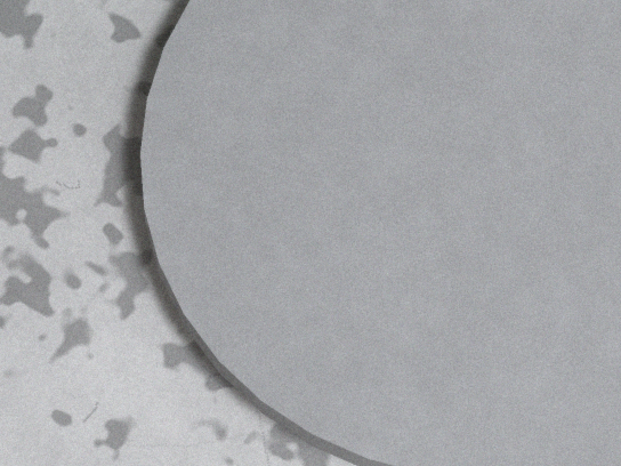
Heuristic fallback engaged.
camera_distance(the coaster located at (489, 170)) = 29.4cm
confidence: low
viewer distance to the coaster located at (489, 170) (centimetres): 72.2
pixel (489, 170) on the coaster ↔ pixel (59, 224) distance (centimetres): 5.8
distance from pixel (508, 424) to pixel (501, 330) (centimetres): 1.3
